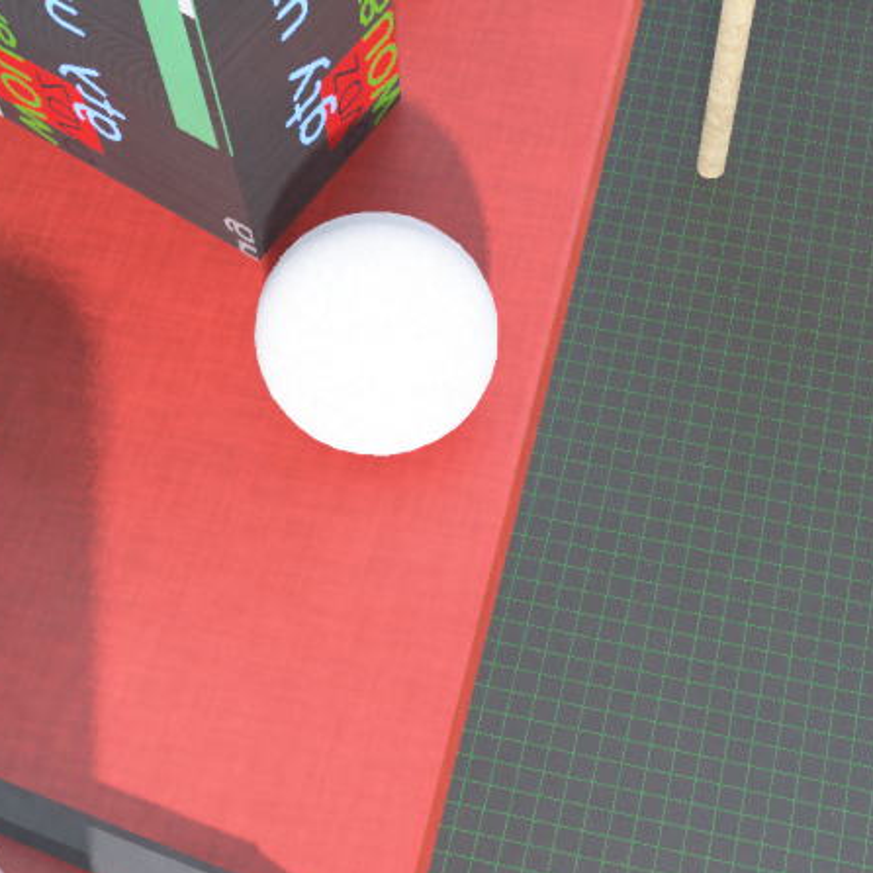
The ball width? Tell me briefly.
54 millimetres
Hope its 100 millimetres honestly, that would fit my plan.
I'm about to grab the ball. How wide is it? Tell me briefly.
Something like 54 millimetres.
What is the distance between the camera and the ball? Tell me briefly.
I'd estimate 335 millimetres.
